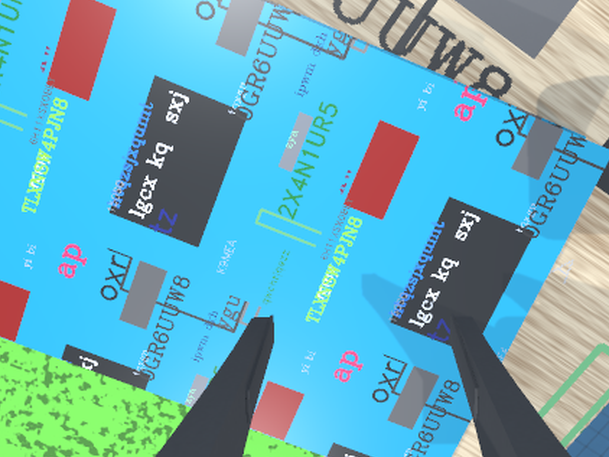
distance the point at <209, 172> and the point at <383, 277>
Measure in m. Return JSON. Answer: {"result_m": 0.068}
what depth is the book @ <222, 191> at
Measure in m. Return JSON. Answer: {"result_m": 0.209}
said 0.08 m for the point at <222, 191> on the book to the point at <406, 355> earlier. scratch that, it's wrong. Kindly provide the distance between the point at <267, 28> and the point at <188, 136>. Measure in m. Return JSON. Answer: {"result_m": 0.043}
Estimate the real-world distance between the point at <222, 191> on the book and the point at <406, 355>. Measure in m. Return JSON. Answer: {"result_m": 0.086}
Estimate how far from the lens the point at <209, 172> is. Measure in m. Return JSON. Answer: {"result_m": 0.207}
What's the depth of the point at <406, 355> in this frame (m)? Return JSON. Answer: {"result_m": 0.221}
